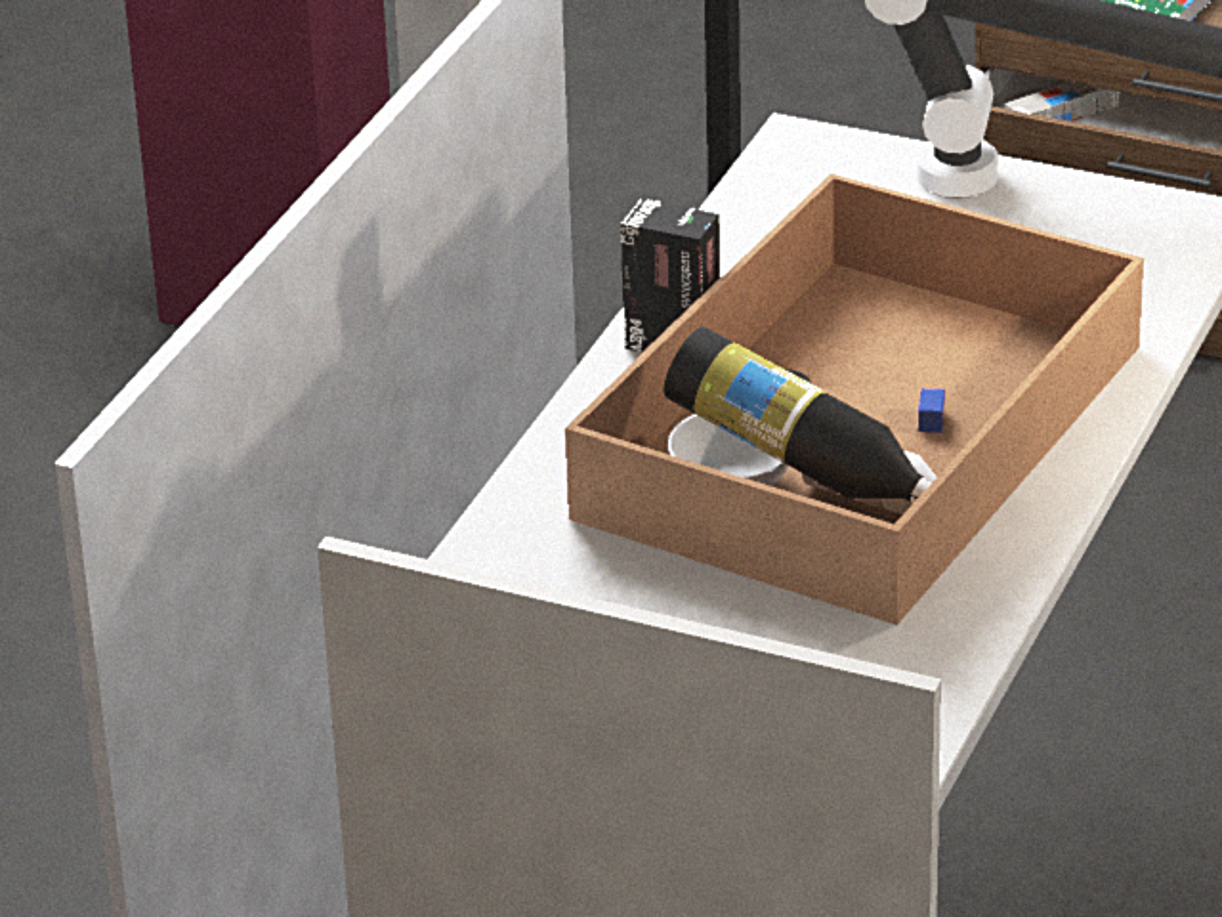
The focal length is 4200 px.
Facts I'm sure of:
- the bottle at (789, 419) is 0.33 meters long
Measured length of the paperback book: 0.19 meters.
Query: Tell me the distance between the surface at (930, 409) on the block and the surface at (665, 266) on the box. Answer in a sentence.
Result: It comes to 0.37 meters.
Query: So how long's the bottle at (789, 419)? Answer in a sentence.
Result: It's 0.33 meters long.
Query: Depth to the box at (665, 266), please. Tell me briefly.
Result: 5.12 meters.
